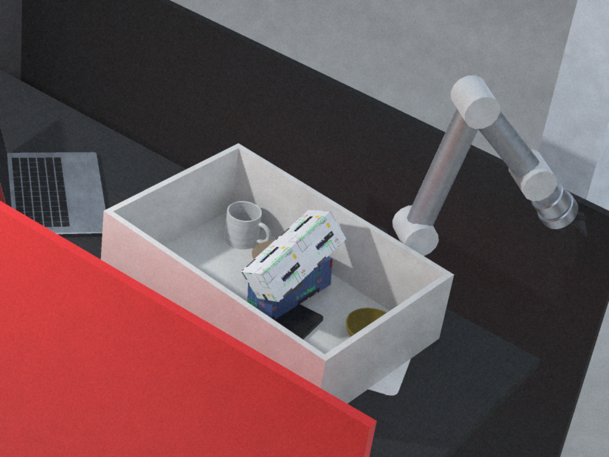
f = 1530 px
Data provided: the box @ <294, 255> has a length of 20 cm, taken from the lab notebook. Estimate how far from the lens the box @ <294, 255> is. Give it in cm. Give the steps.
Actual size = 20.0 cm, as given
Endpoints: (254, 291), (334, 218)
Size in pixels = sqrt((334 - 254)^2 + (291 - 218)^2) = 108 px
Depth = focal length * actual size / size in pixels = 1530 * 20.0 / 108 = 283.3 cm
